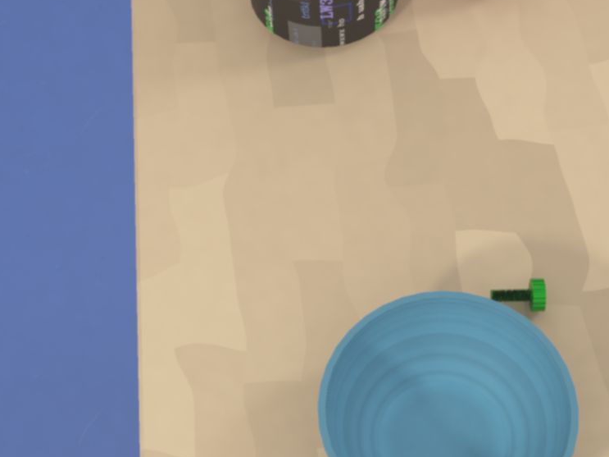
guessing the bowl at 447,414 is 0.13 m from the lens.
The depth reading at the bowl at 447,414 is 0.49 m.
